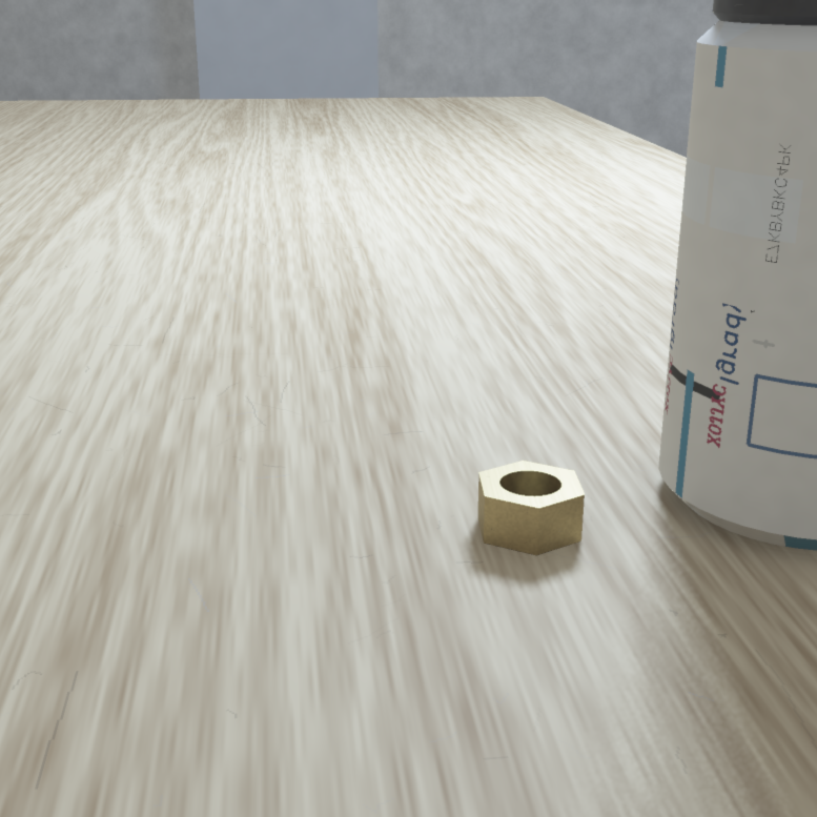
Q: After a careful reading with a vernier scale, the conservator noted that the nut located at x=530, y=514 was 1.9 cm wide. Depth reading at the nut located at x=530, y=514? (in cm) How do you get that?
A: True size ~ 1.9 cm (your figure)
Opposite edges: (479, 507), (583, 509)
Size in the image = sqrt((583 - 479)**2 + (509 - 507)**2) = 104 px
Focal length ~ 1130 px
Depth = focal length * true size / size in the image = 1130 * 1.9 / 104 = 20.6 cm
